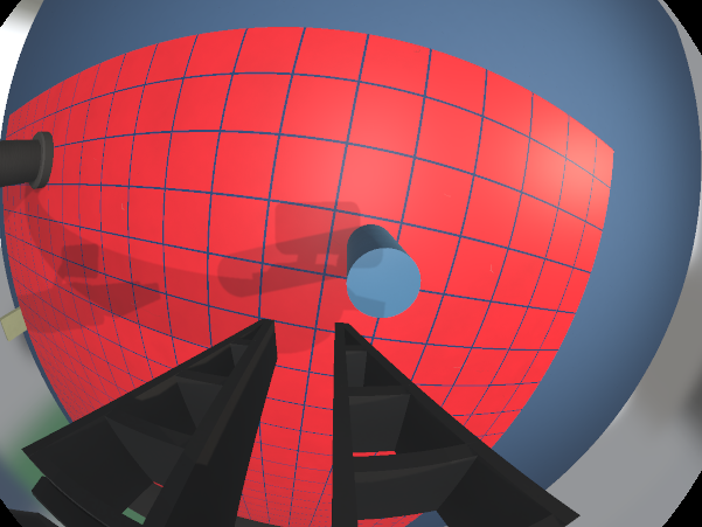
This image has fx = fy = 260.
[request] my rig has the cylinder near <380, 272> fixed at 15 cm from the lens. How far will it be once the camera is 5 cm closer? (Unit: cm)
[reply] 10 cm
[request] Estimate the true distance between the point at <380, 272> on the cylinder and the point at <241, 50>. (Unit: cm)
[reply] approx. 25.3 cm
